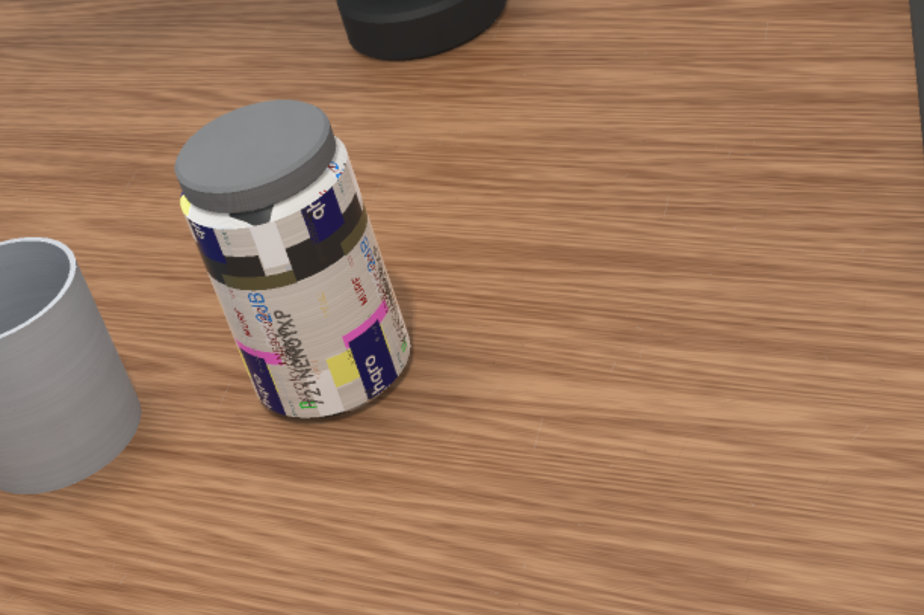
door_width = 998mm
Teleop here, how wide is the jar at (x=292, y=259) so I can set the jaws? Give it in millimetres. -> About 80mm.
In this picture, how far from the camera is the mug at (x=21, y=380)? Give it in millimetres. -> About 903mm.
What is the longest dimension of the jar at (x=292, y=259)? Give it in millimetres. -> About 157mm.
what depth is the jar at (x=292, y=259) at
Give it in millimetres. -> About 866mm.
